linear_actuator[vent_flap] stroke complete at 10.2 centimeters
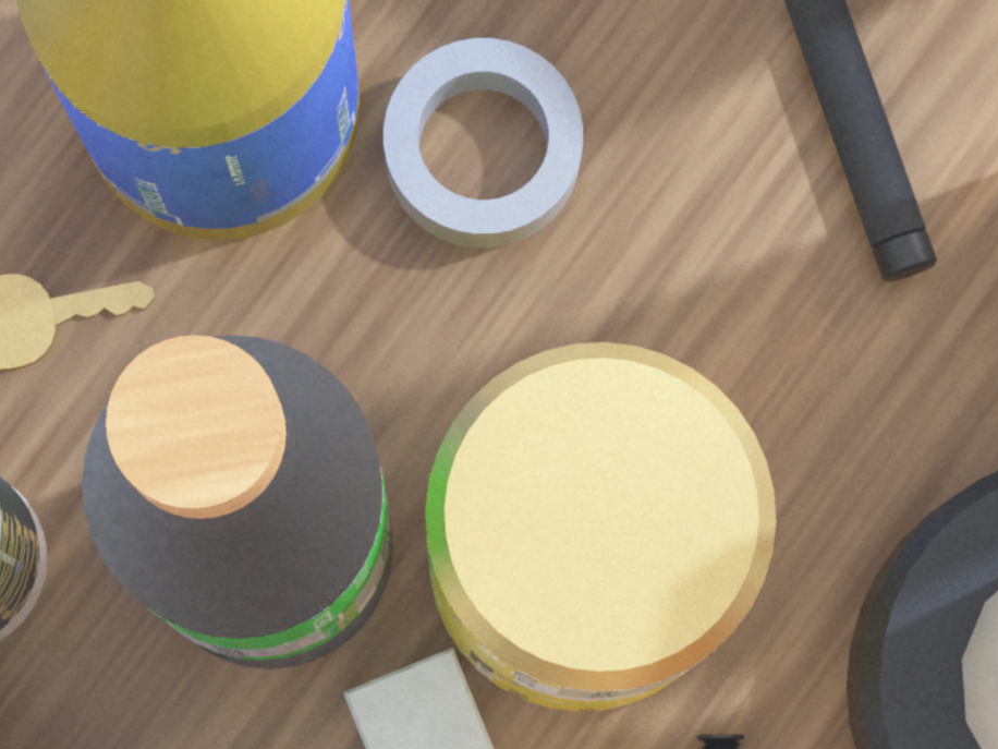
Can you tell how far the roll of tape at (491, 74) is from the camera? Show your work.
Actual size ≈ 4.8 cm
Edges: (384, 143), (582, 143)
Size in the image = 582 − 384 = 198 px
Focal length ≈ 3160 px
Depth = focal length × actual size / size in the image = 3160 × 4.8 / 198 = 76.6 cm
